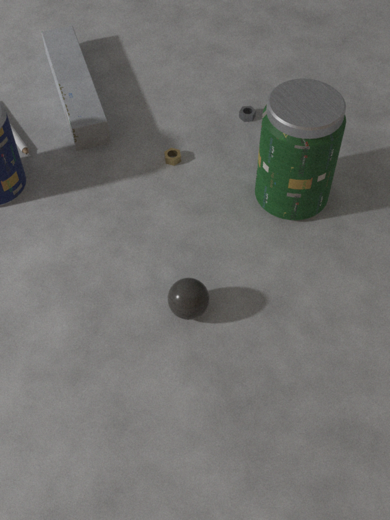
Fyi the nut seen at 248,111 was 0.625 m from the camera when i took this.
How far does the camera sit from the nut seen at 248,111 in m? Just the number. 0.625
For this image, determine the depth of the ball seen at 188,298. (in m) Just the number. 0.467
